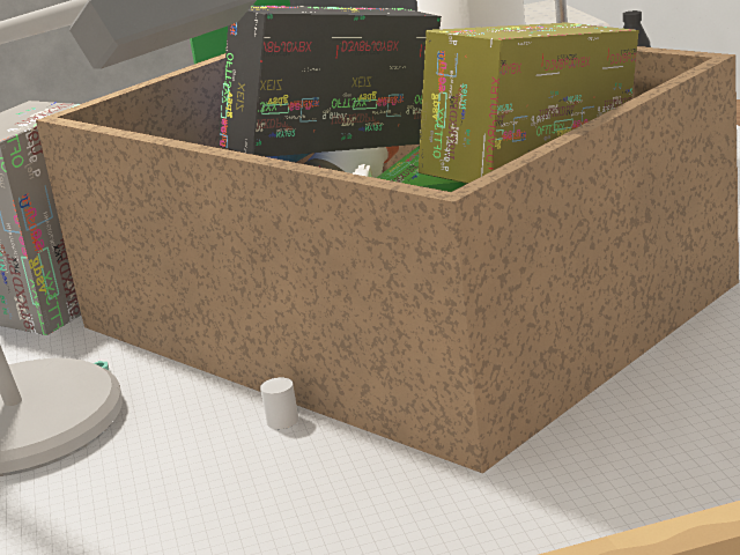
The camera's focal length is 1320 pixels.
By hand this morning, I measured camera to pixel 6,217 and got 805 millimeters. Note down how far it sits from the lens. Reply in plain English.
From what you told me, 805 millimeters.
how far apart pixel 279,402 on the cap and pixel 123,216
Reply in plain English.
It comes to 157 millimeters.
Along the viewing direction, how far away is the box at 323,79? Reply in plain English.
That's 719 millimeters.
